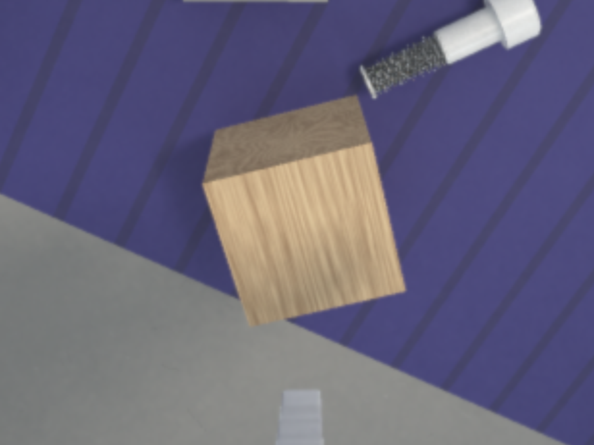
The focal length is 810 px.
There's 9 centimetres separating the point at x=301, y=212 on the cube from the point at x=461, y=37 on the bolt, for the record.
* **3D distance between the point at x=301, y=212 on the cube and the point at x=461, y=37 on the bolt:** 9 centimetres
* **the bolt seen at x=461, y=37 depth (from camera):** 30 centimetres
